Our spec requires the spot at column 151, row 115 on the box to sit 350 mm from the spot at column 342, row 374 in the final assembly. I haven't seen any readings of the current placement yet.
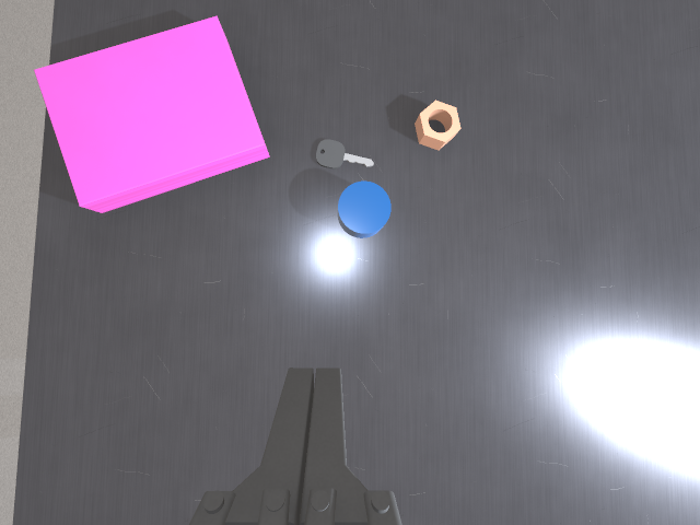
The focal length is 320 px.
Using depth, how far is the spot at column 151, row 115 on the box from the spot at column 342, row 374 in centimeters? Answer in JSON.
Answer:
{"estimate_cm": 25.5}
